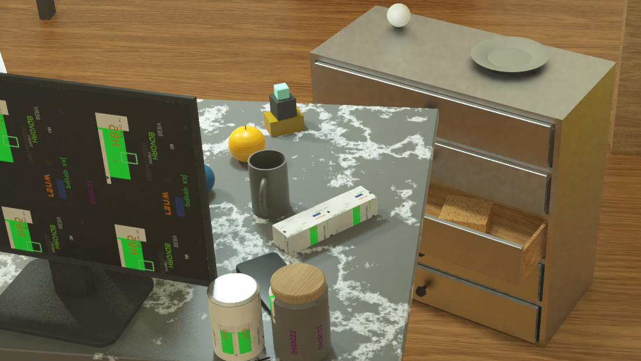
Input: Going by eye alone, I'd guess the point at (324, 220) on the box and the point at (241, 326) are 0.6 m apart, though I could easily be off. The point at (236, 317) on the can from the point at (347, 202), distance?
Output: 0.39 m
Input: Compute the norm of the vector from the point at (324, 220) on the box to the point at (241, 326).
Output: 0.32 m
